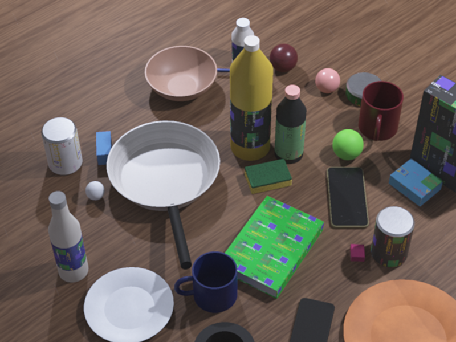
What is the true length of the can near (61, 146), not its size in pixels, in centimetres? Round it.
Around 13 centimeters.
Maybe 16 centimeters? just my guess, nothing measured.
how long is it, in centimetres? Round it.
Around 13 centimeters.
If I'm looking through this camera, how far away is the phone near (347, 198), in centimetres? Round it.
Around 205 centimeters.
